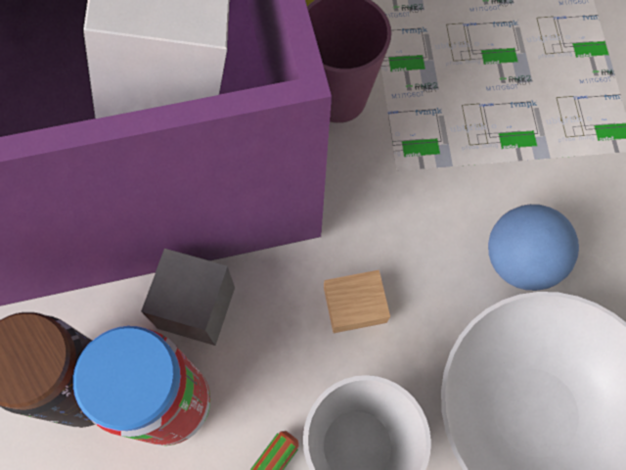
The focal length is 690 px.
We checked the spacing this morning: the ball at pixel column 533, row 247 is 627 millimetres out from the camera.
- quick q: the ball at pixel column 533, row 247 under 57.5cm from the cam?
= no
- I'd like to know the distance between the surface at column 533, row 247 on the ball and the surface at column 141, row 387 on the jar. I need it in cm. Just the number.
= 36.5
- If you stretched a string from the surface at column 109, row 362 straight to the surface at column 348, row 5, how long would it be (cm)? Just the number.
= 41.1
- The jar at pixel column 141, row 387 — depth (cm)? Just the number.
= 48.8
